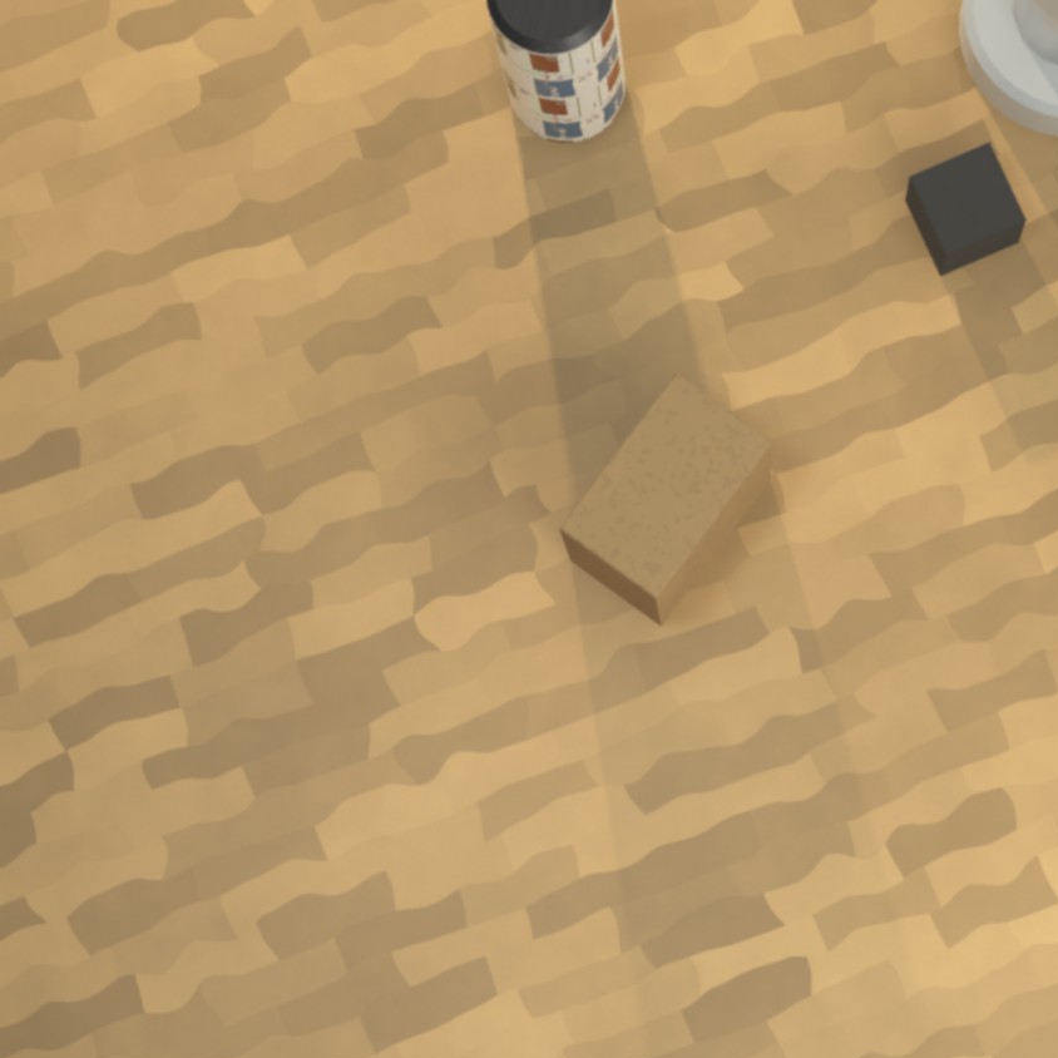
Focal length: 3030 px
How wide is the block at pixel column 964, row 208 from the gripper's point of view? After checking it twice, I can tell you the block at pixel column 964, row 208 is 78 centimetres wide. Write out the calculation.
78 centimetres can't be right, so I'll go by the picture.
Depth ≈ 134.1 cm
Endpoints: (918, 229), (1010, 189)
Span in the image = sqrt((1010 - 918)^2 + (229 - 189)^2) = 100 px
Physical span = depth * span in the image / focal length = 134.1 * 100 / 3030 = 4.4 cm
